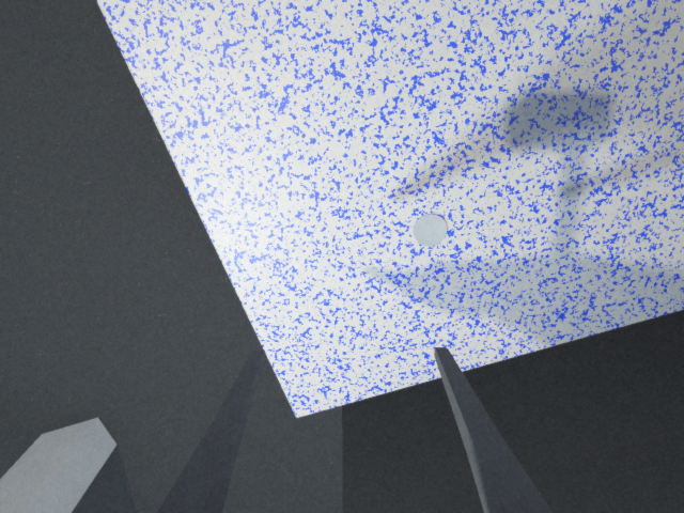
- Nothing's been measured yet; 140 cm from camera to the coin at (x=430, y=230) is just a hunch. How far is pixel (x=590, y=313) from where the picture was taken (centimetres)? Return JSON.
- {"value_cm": 32.7}
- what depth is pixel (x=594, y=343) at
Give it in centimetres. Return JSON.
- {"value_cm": 54.7}
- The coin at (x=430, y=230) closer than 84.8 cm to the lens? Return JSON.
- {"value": true}
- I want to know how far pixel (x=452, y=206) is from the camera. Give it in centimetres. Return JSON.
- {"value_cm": 29.5}
